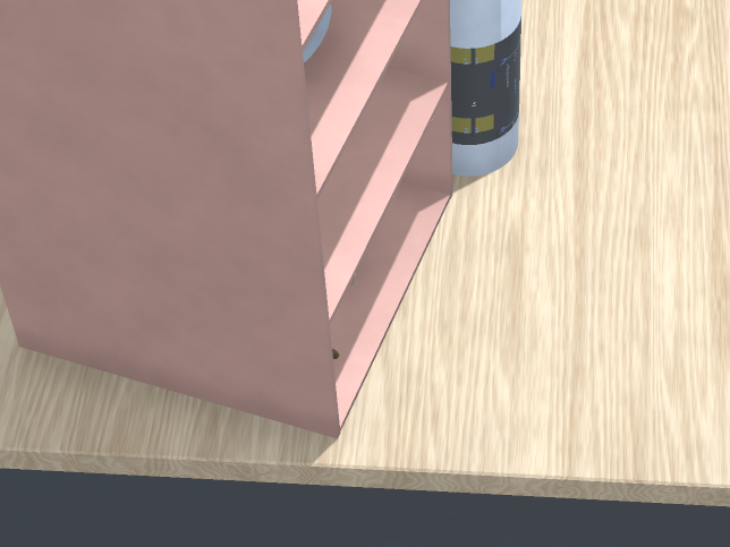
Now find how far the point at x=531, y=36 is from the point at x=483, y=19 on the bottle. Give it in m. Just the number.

0.26

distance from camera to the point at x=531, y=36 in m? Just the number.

1.77

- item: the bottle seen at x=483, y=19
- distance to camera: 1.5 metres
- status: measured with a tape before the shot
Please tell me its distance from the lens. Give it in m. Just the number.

1.5

